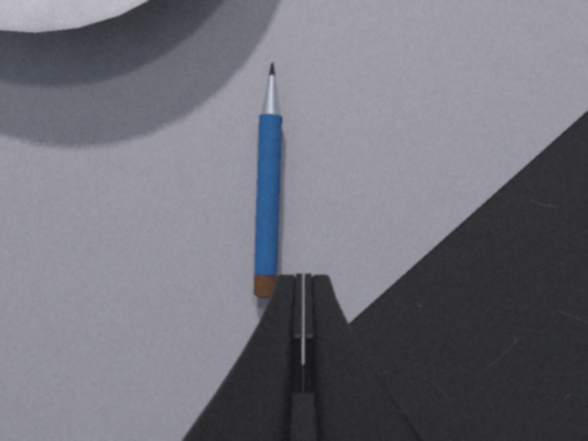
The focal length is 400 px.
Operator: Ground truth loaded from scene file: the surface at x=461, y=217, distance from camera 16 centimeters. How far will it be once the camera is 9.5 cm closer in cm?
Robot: 6.5
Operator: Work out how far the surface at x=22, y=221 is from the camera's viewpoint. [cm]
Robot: 16.7
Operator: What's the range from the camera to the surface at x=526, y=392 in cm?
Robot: 16.2
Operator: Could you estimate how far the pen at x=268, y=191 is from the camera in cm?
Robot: 15.3
